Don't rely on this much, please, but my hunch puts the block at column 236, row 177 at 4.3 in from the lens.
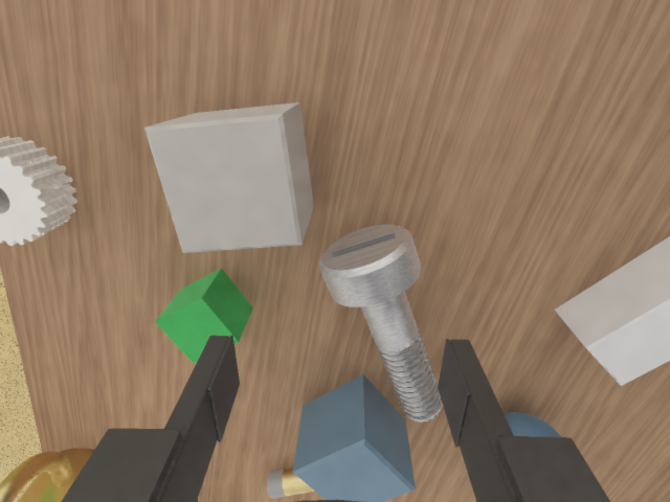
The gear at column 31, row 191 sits 5.6 in from the camera.
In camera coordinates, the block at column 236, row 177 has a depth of 4.5 in.
